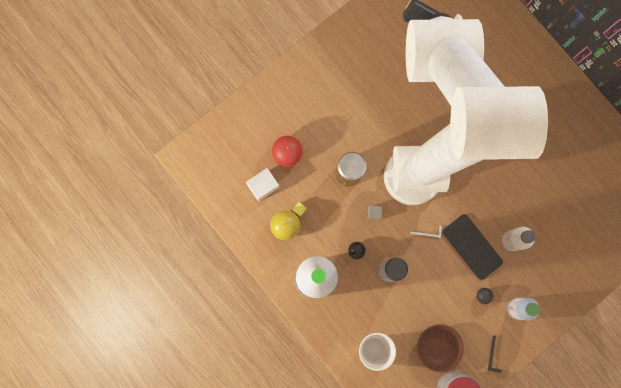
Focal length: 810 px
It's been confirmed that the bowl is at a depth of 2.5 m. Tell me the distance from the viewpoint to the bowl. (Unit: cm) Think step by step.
Depth ≈ 250.0 cm (your figure)
There's nothing to calculate: the depth is 250.0 cm.
